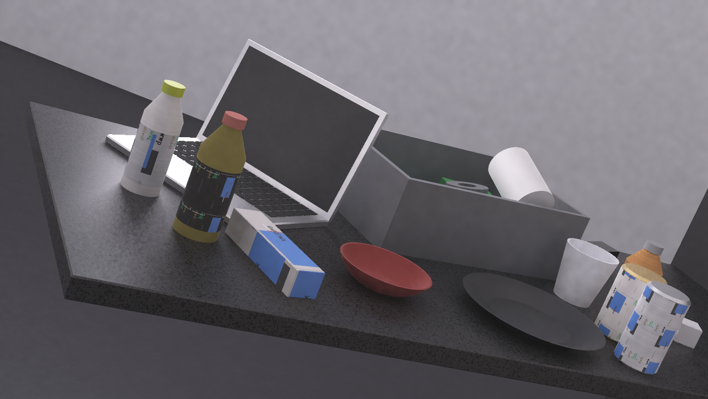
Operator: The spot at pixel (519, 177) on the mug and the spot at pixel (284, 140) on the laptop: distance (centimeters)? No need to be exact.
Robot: 39 centimetres.
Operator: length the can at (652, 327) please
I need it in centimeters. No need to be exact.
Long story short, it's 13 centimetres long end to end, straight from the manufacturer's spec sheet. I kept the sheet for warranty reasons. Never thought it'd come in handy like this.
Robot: 13 centimetres.
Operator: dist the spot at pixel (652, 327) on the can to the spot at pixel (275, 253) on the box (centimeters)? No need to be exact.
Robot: 55 centimetres.
